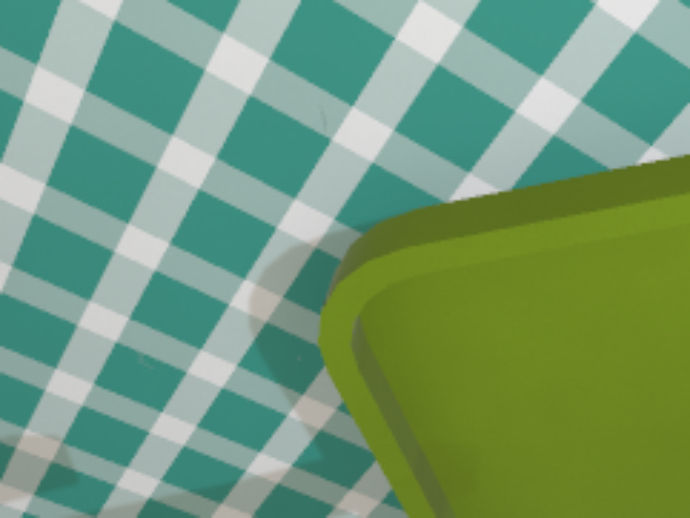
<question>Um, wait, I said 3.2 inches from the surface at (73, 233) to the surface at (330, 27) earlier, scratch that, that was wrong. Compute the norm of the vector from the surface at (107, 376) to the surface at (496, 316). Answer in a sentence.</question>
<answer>Going straight from the surface at (107, 376) to the surface at (496, 316) covers 2.9 inches.</answer>
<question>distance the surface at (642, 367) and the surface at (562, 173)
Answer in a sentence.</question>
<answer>The surface at (642, 367) and the surface at (562, 173) are 1.6 inches apart.</answer>
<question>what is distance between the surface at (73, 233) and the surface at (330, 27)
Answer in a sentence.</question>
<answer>The Euclidean distance from the surface at (73, 233) to the surface at (330, 27) measures 2.3 inches.</answer>
